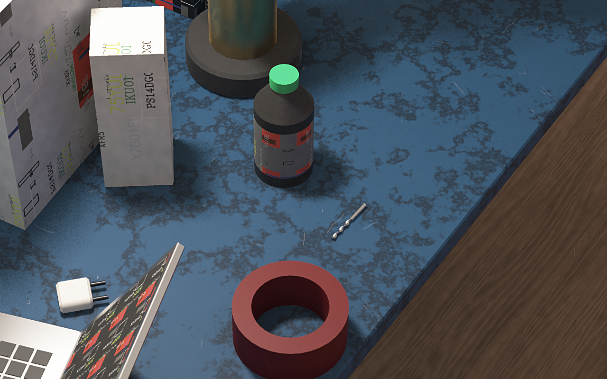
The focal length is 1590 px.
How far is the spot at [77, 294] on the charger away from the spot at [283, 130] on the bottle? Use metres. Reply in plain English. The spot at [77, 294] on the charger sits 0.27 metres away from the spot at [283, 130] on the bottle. The spot at [77, 294] on the charger and the spot at [283, 130] on the bottle are 0.27 metres apart.
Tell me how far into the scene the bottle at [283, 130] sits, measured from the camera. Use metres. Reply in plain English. The distance from the camera to the bottle at [283, 130] is 1.64 metres.
